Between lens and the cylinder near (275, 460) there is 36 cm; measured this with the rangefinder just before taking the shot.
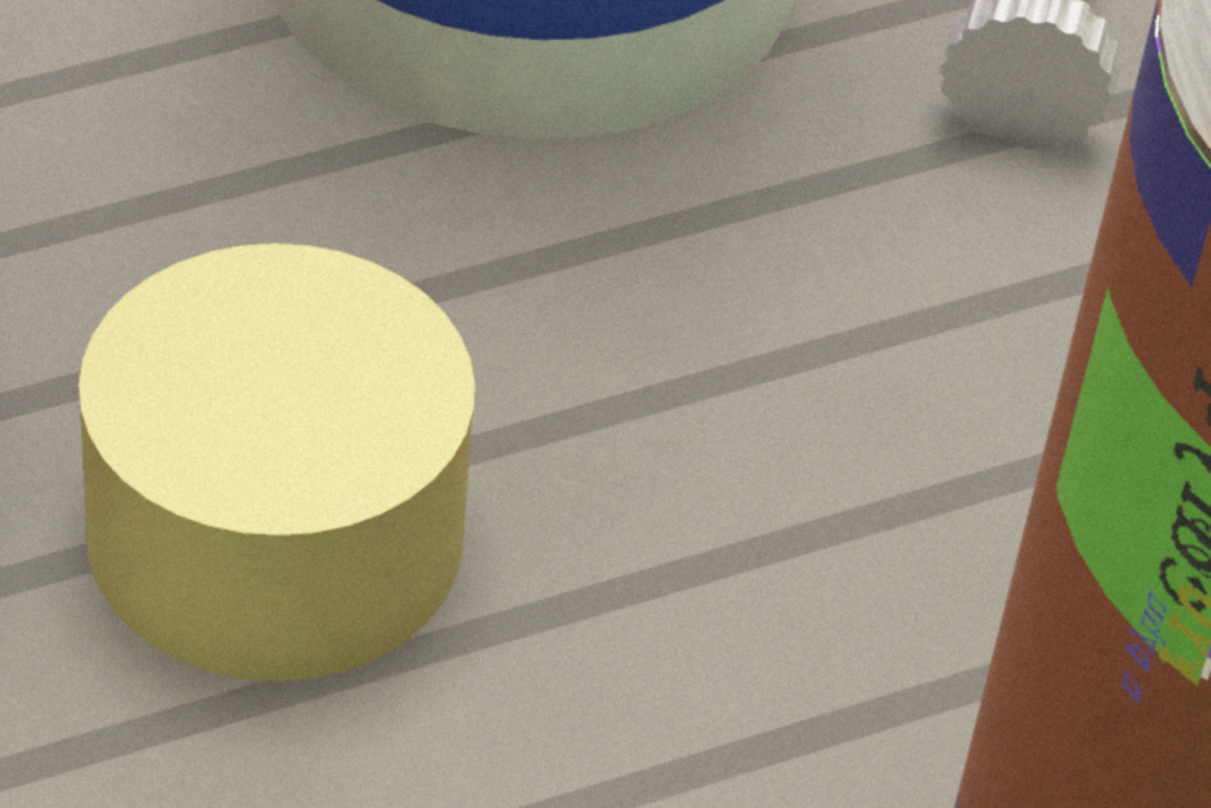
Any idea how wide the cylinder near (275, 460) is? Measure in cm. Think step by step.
Depth = 36.0 cm (given)
Endpoints: (83, 462), (468, 462)
Size in the image = 468 - 83 = 385 px
Focal length ≈ 3630 px
Actual size = depth · size in the image / focal length = 36.0 · 385 / 3630 = 3.8 cm
